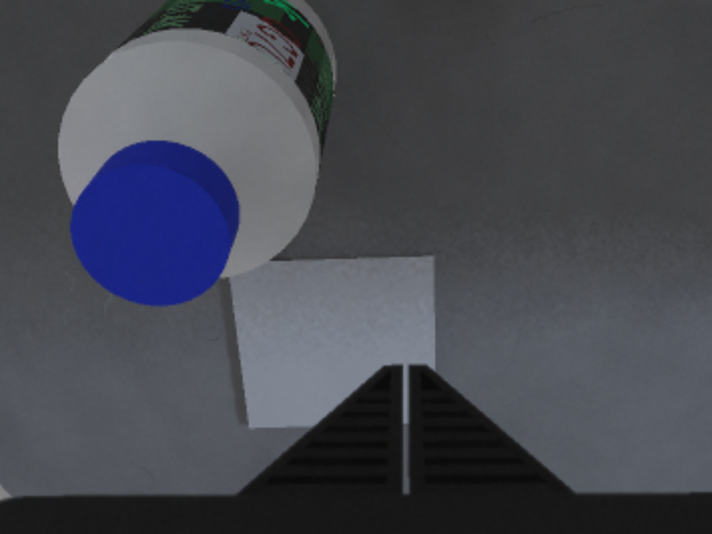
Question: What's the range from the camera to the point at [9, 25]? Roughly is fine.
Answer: 27 centimeters

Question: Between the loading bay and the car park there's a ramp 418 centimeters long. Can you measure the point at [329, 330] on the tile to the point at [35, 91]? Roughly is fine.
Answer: 12 centimeters

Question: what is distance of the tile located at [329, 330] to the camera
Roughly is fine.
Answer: 32 centimeters

